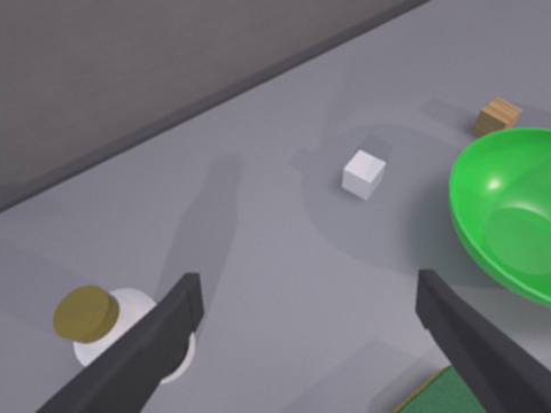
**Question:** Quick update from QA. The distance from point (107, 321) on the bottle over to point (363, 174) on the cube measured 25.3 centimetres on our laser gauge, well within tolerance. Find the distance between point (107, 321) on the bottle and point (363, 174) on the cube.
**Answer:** 25.3 centimetres.

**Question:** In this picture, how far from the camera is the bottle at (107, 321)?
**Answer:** 19.4 centimetres.

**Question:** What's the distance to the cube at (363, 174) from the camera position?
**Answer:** 33.6 centimetres.

